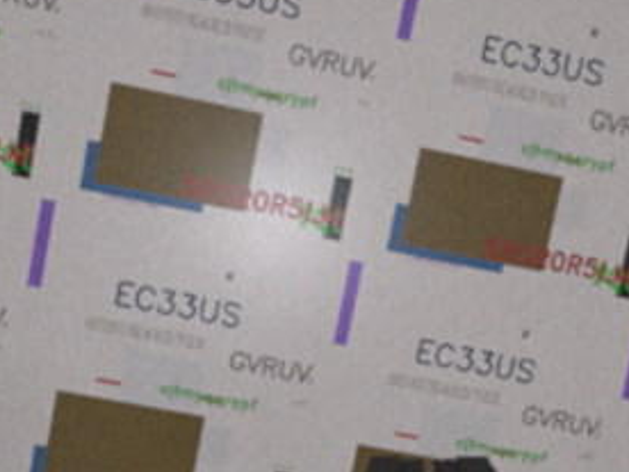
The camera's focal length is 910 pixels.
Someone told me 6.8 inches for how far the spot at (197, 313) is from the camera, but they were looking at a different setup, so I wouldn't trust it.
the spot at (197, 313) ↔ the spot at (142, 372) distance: 0.5 inches
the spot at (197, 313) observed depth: 5.9 inches
